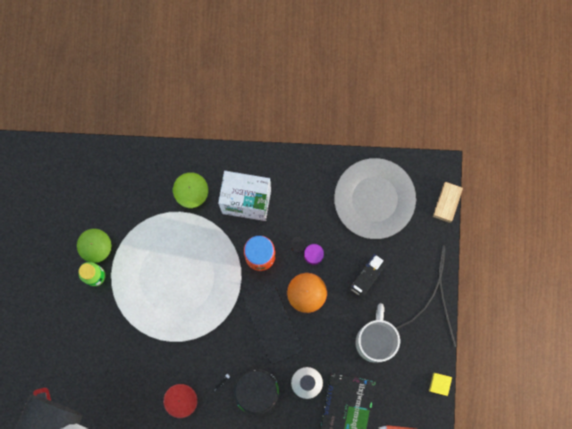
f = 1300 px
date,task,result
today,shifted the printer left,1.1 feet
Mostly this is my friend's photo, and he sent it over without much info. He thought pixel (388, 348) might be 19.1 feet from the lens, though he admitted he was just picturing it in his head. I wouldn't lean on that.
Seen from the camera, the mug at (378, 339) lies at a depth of 8.8 feet.
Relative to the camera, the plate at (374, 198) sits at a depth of 8.9 feet.
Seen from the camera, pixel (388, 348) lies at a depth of 8.7 feet.
